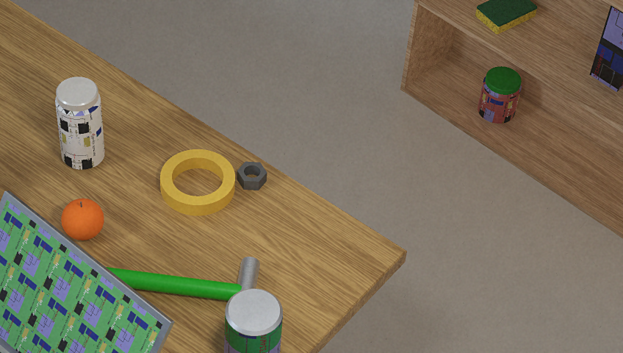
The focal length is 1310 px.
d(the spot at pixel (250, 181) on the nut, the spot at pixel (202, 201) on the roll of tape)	0.08 m
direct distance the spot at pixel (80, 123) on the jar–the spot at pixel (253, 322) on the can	0.42 m
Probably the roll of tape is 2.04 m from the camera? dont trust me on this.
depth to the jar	1.88 m
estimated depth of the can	1.66 m
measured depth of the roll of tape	1.9 m
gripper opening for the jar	0.06 m
